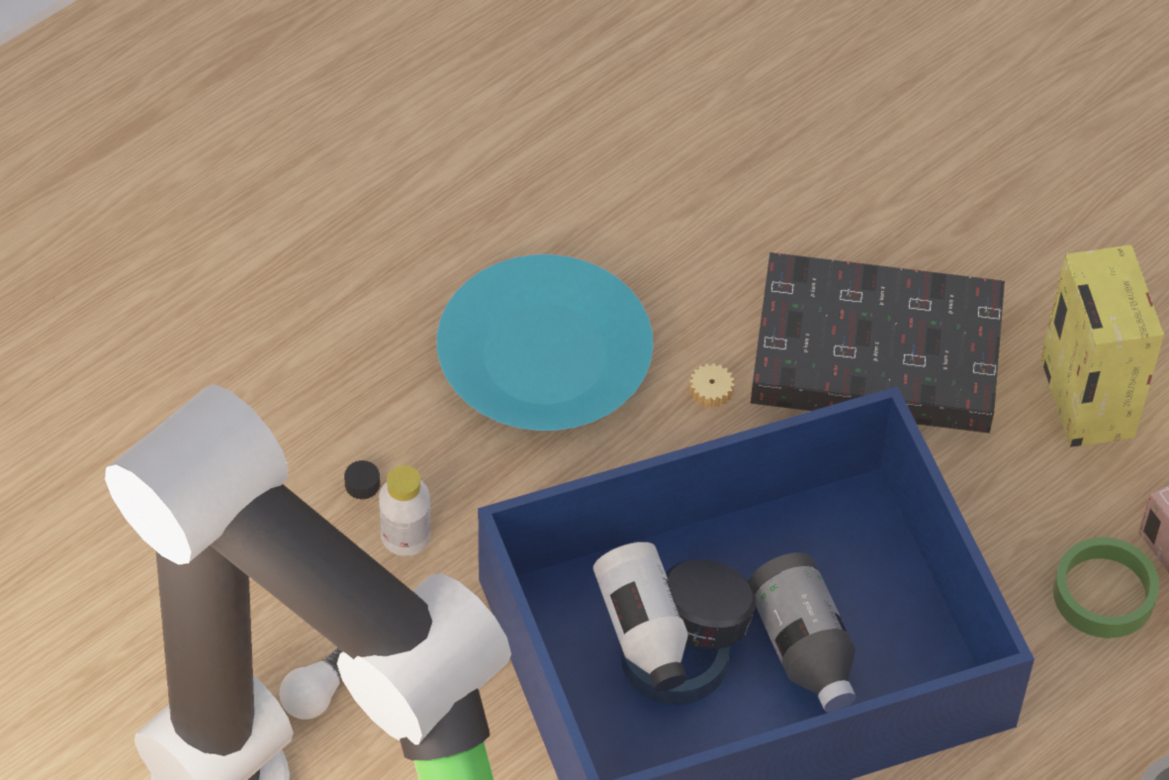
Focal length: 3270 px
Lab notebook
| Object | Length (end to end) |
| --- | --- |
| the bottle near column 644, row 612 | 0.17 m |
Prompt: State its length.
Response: 0.17 m.

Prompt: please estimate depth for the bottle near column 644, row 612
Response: 3.66 m.

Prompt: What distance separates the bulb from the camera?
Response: 3.69 m.

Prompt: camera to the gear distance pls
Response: 3.98 m.

